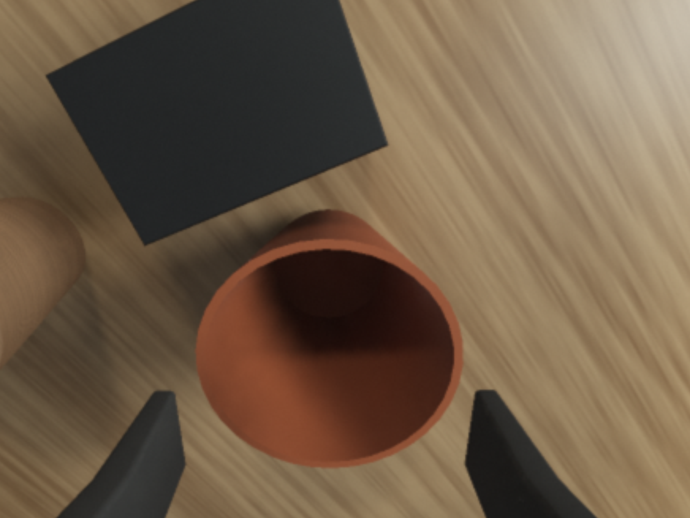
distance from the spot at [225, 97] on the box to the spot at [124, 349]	176 millimeters
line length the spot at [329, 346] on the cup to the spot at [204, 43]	142 millimeters
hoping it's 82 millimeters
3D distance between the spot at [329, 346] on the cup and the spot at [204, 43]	142 millimeters
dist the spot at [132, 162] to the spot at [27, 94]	110 millimeters
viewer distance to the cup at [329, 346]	213 millimeters
